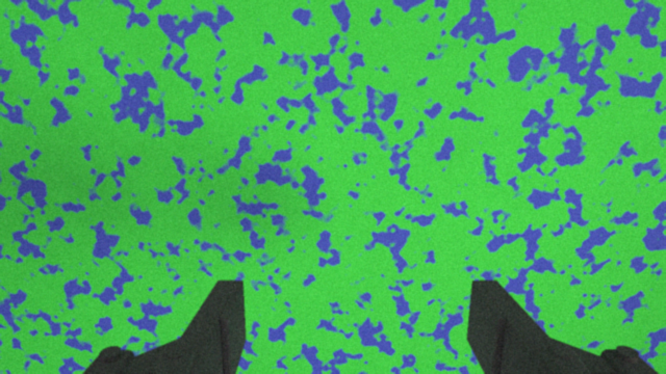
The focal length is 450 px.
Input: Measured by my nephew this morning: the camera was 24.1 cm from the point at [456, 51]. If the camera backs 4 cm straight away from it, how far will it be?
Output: 28.1 cm
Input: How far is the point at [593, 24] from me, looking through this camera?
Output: 23.6 cm
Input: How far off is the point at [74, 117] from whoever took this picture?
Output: 25.5 cm
